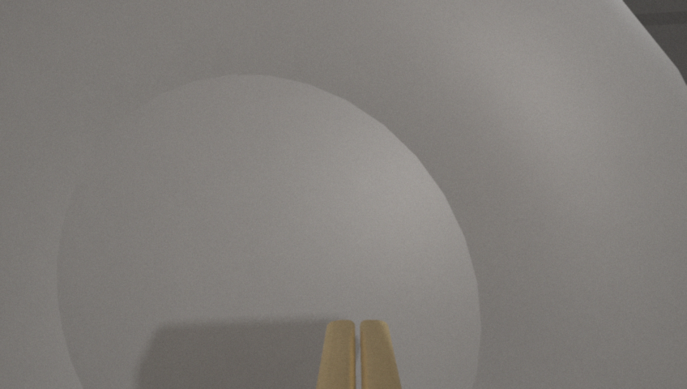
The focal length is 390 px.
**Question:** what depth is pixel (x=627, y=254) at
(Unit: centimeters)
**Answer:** Approx. 8.6cm.

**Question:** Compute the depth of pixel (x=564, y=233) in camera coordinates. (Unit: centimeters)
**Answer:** Approx. 9.1cm.

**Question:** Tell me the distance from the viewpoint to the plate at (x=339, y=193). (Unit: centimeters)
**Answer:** Approx. 11cm.

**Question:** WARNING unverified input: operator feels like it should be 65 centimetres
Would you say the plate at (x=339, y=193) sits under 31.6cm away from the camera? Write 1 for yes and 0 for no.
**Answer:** 1

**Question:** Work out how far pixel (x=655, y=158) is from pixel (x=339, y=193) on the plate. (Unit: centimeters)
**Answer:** Approx. 7.3cm.

